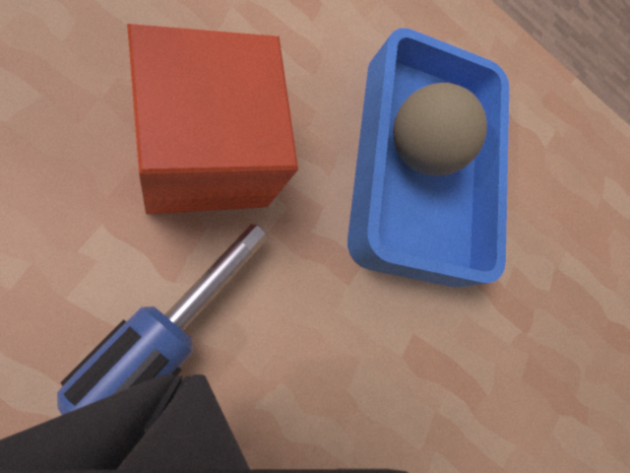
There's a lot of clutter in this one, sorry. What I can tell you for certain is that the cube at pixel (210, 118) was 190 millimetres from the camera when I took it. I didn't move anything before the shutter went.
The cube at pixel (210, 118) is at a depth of 190 millimetres.
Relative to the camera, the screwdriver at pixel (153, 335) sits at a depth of 196 millimetres.
